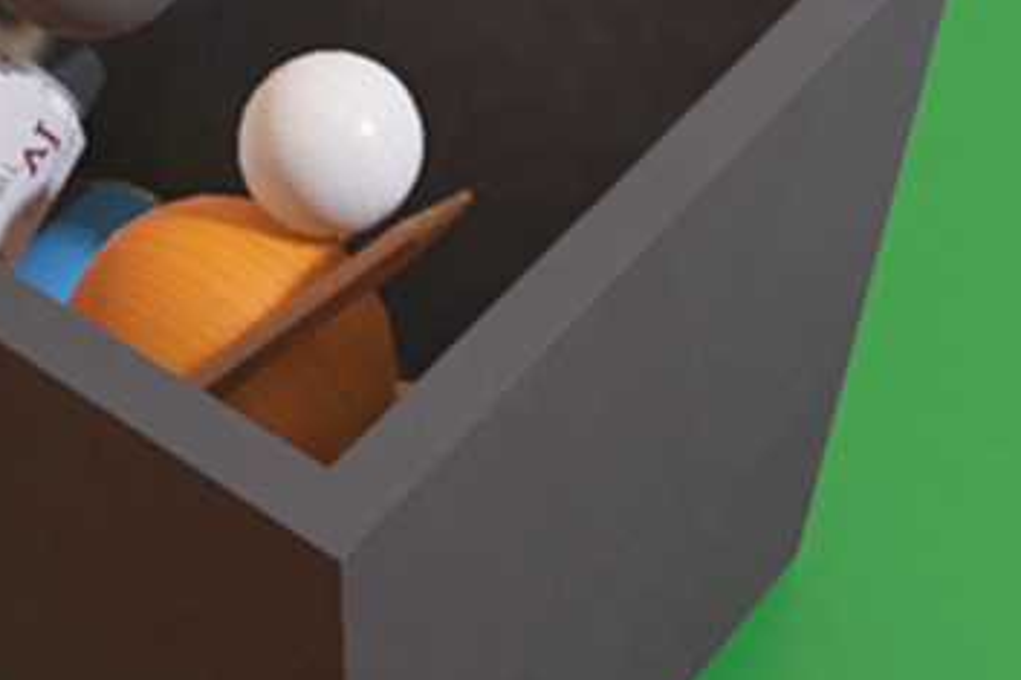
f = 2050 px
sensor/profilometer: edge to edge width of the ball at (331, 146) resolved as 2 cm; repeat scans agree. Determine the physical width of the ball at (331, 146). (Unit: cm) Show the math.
Actual size ~ 2.0 cm, as given
No estimate is needed, so the answer is 2.0 cm.
